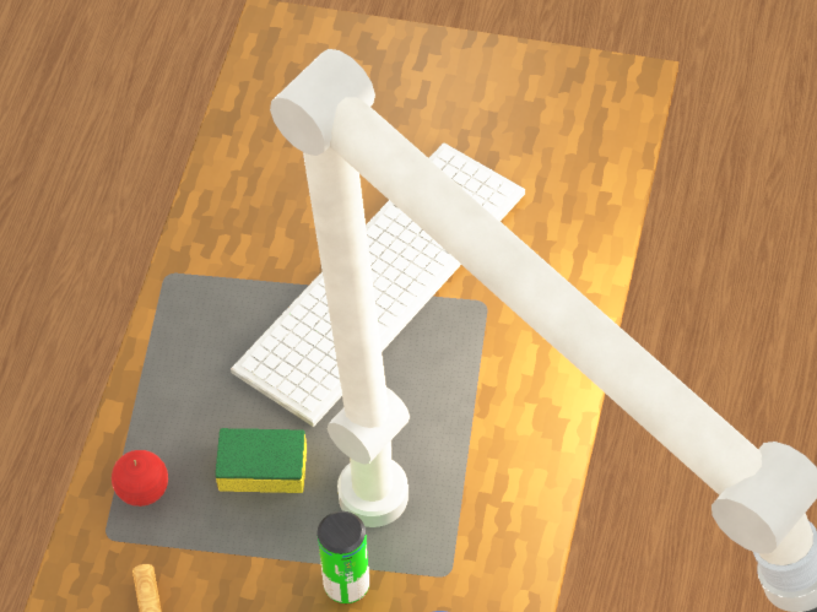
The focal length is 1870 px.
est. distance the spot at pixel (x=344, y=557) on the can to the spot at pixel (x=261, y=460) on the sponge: 22 centimetres
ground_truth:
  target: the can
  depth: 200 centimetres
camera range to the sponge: 216 centimetres
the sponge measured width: 10 centimetres
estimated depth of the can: 200 centimetres
